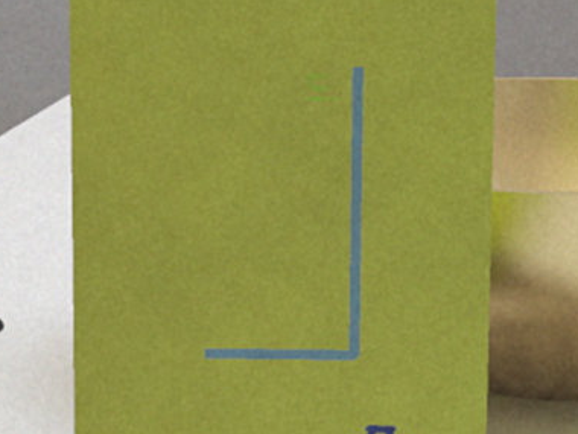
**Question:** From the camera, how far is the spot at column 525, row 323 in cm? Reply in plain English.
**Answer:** Approximately 61 cm.

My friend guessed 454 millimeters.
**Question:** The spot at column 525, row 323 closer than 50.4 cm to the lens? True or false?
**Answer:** False

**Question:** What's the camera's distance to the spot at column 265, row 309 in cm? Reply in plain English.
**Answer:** The camera is 41.2 cm from the spot at column 265, row 309.

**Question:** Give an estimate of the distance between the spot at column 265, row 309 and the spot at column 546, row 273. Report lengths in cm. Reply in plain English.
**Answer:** About 19.7 cm, straight-line.

